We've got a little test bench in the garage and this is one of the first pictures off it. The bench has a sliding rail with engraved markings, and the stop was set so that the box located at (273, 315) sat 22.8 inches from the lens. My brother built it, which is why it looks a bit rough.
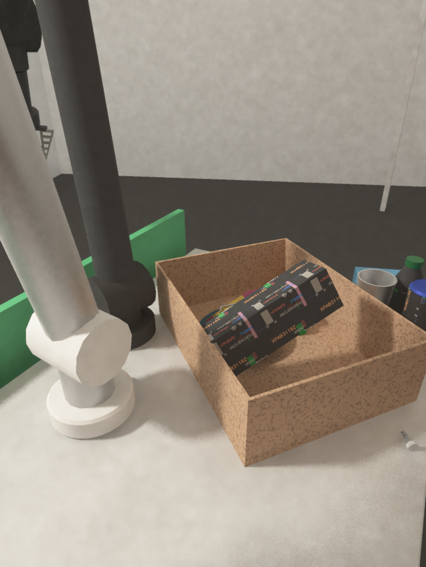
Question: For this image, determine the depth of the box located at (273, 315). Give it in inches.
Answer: 22.8 inches

